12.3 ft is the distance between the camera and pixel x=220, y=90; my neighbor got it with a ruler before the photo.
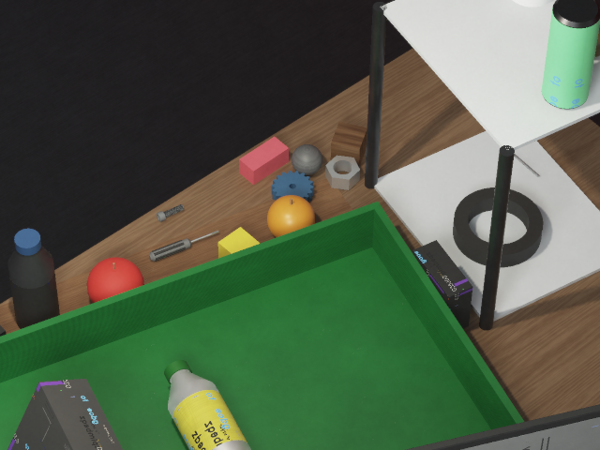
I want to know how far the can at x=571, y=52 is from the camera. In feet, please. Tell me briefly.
7.7 ft.
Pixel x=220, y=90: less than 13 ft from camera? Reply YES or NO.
YES
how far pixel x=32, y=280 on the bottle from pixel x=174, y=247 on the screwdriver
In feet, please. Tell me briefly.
Straight line: 0.7 ft.
